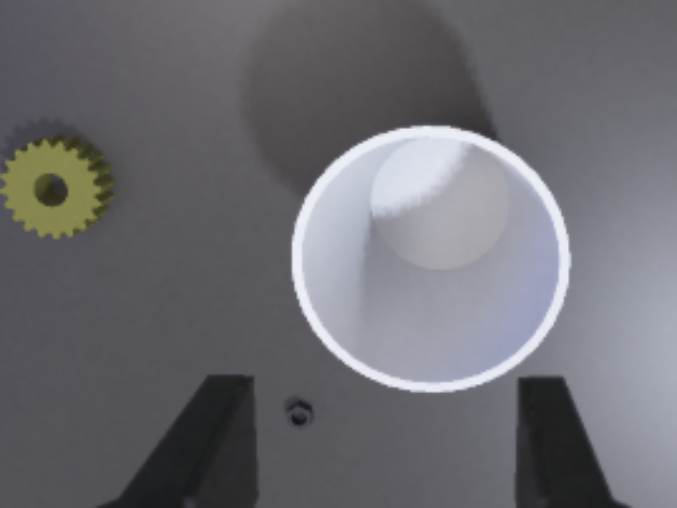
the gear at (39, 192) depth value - 35.4 centimeters
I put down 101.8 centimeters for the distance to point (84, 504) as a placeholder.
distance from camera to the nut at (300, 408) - 37.1 centimeters
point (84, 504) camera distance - 40.5 centimeters
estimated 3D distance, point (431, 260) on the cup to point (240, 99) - 9.5 centimeters
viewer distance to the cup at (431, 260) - 34.5 centimeters
